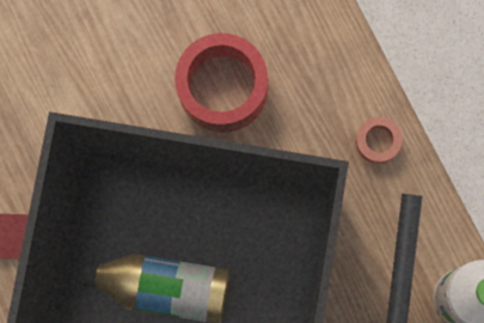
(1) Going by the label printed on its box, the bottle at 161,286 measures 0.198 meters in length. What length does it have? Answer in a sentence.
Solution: Along its longest axis, the bottle at 161,286 measures 0.198 meters.
